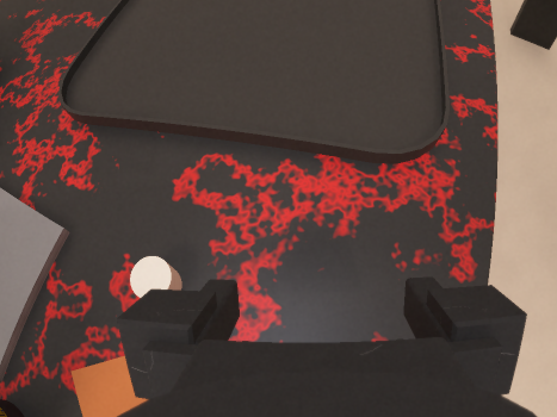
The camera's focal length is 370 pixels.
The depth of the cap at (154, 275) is 16.8 centimetres.
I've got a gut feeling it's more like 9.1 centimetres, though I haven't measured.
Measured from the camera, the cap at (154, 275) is 16.8 centimetres away.
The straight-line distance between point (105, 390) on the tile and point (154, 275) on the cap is 6.7 centimetres.
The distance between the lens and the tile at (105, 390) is 15.9 centimetres.
